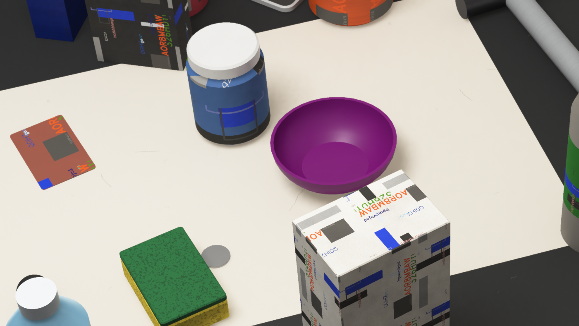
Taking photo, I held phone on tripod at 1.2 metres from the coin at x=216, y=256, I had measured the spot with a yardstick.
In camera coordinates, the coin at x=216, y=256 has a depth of 1.2 metres.
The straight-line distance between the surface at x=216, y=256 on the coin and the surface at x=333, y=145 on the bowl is 0.16 metres.
